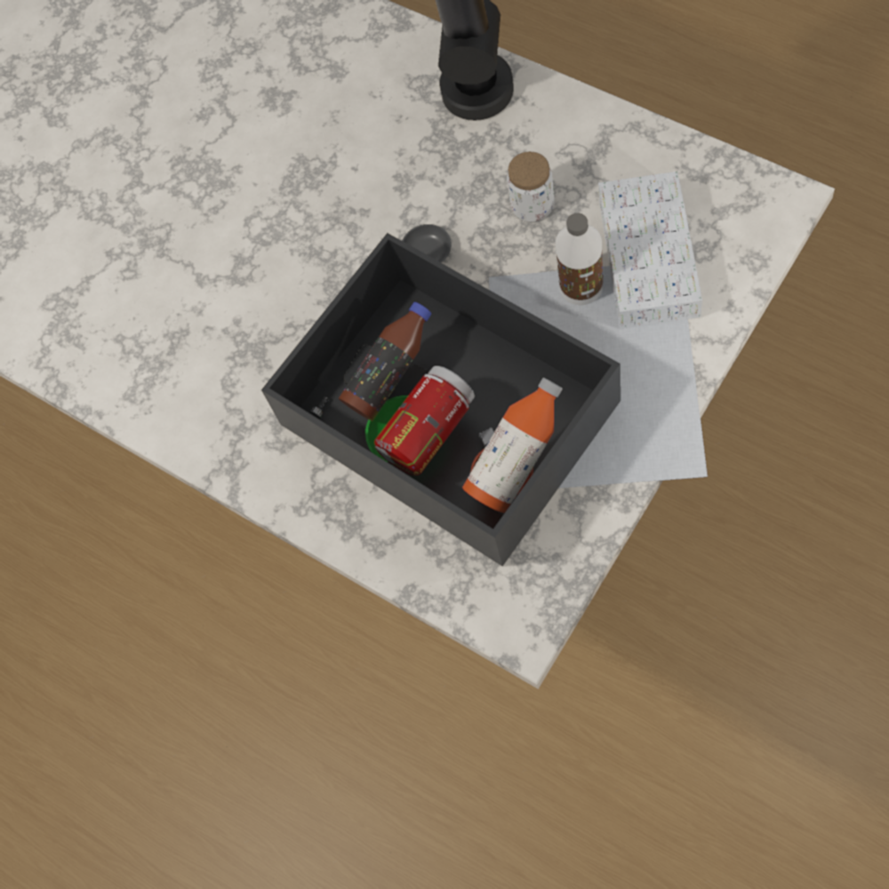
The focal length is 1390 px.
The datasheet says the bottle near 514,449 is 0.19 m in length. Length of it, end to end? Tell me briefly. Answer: 0.19 m.
